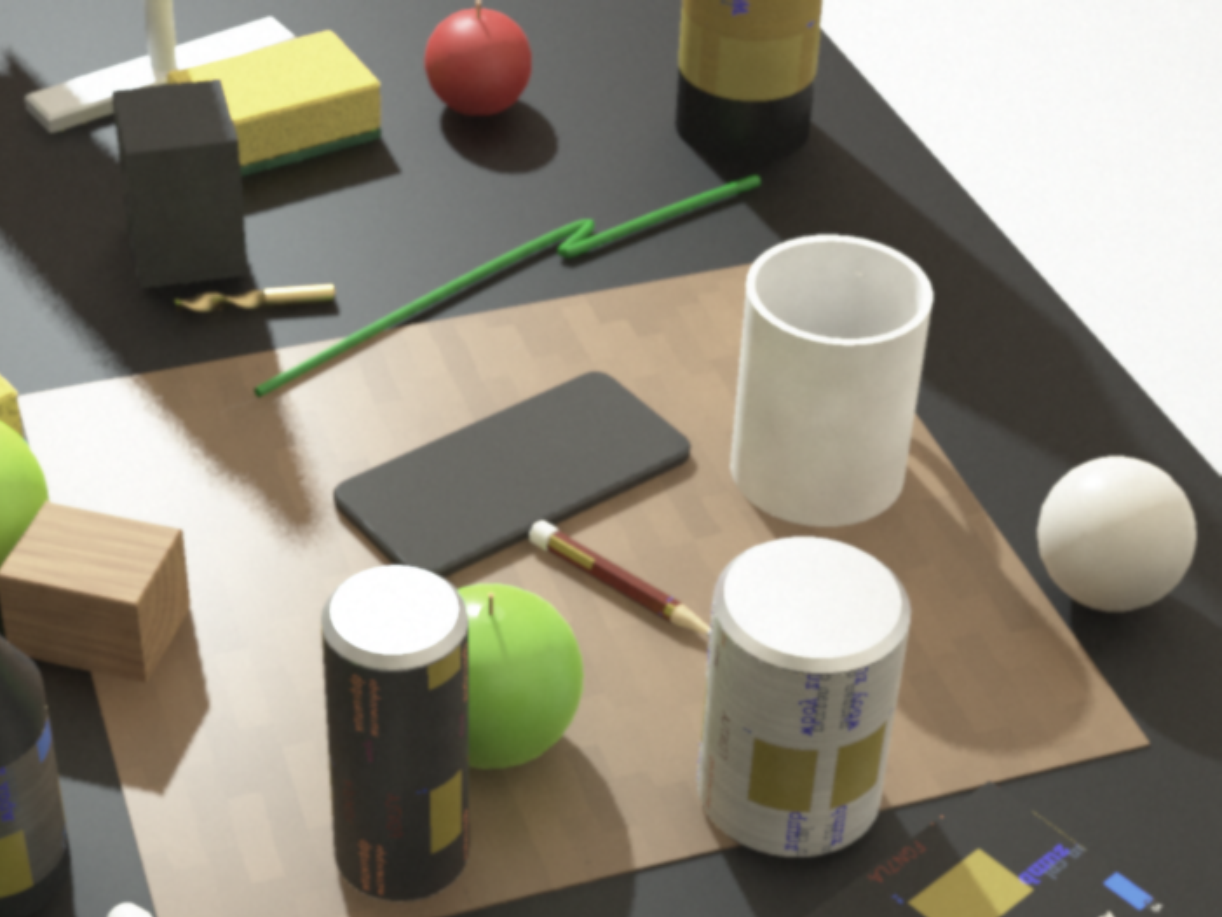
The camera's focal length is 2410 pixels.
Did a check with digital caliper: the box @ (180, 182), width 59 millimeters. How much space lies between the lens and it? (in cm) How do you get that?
True size = 5.9 cm (from the question)
Edge pixels: (122, 189), (240, 176)
Size in pixels = sqrt((240 - 122)**2 + (189 - 176)**2) = 119 px
Depth = focal length * true size / size in pixels = 2410 * 5.9 / 119 = 119.5 cm
